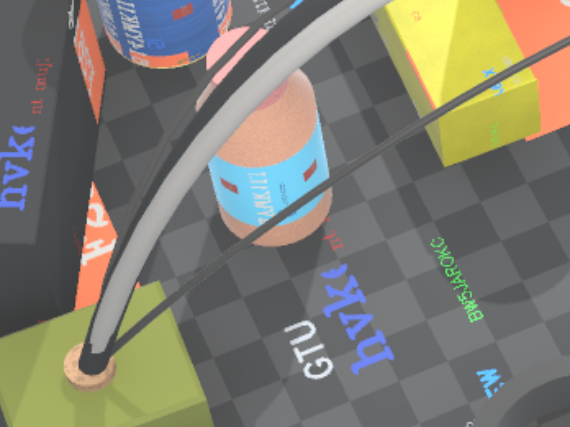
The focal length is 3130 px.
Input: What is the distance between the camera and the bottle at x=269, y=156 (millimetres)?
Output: ~1190 mm
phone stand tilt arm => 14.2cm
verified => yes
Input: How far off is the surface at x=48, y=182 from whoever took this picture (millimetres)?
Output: ~1187 mm
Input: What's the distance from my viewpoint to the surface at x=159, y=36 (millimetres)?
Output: ~1272 mm
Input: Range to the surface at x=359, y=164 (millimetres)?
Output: ~1134 mm
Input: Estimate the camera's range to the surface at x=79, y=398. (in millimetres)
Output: ~1180 mm
